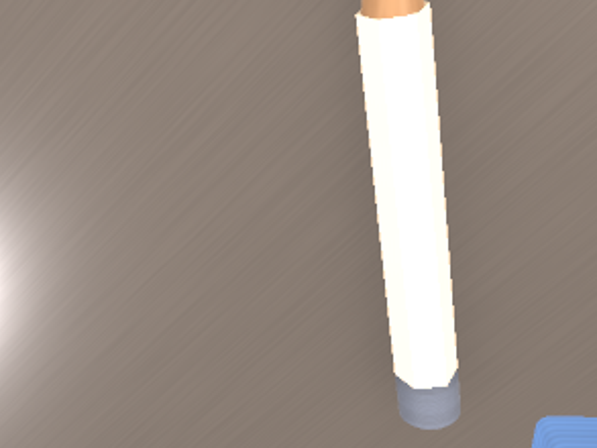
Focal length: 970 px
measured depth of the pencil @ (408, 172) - 5.8 inches
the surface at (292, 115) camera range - 6 inches
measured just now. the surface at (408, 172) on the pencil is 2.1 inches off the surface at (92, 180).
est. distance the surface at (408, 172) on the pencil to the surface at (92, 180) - 2.1 inches
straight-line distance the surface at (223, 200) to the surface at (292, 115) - 0.8 inches
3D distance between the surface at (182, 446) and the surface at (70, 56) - 3.3 inches
